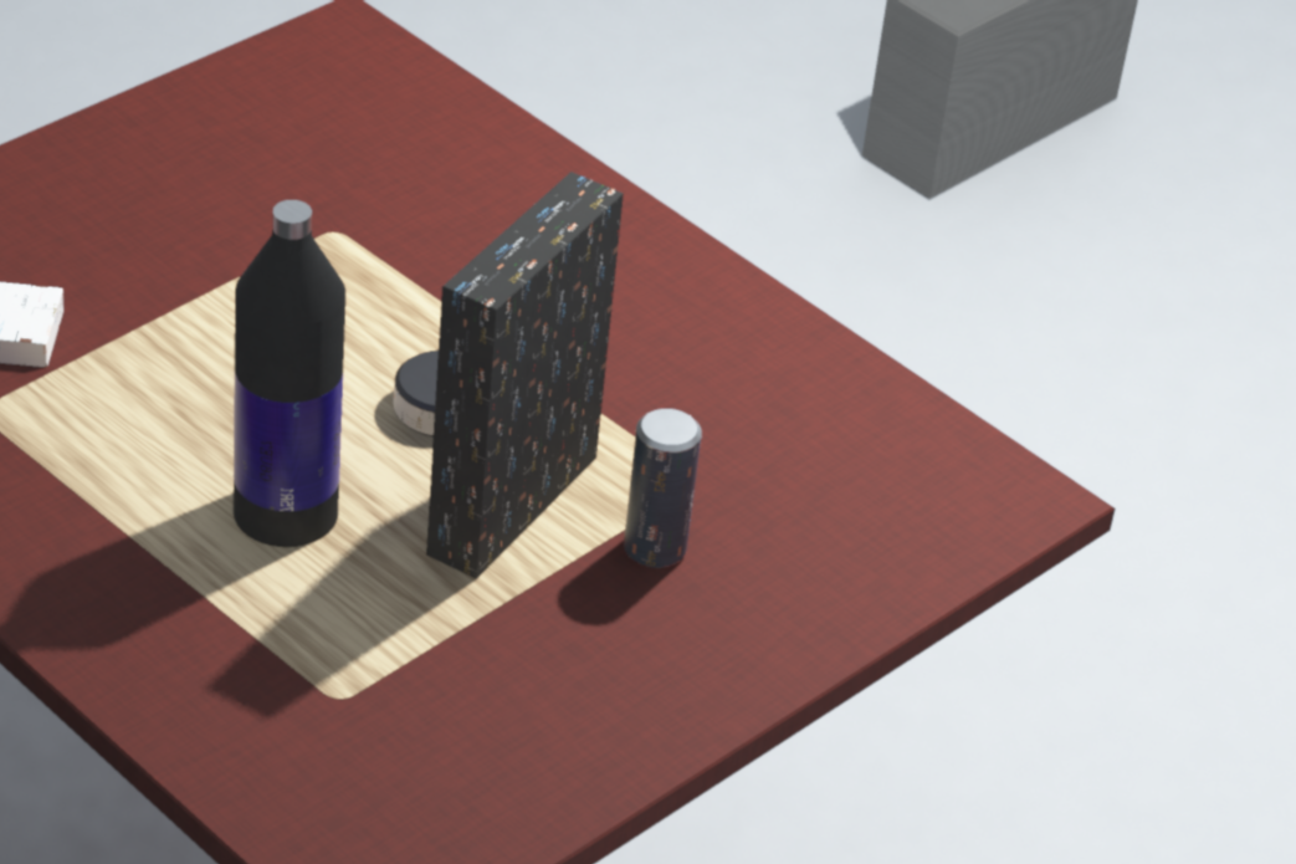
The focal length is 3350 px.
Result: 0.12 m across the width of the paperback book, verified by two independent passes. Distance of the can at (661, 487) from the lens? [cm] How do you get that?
Real span ~ 5.3 cm
Endpoints: (630, 484), (694, 492)
Span in the image = sqrt((694 - 630)**2 + (492 - 484)**2) = 64 px
Distance from the camera = focal length * real span / span in the image = 3350 * 5.3 / 64 = 277.4 cm
